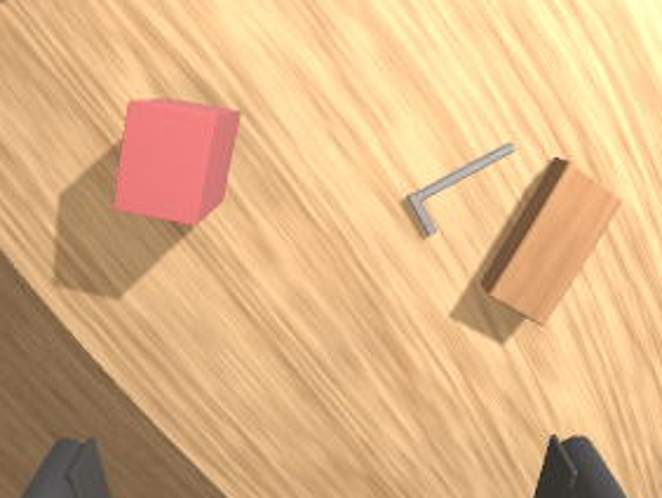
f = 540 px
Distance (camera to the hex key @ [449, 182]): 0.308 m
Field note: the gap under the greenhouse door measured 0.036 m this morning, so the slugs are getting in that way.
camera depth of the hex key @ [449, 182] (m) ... 0.308
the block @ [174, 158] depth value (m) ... 0.248
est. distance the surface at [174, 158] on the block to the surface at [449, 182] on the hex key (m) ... 0.153
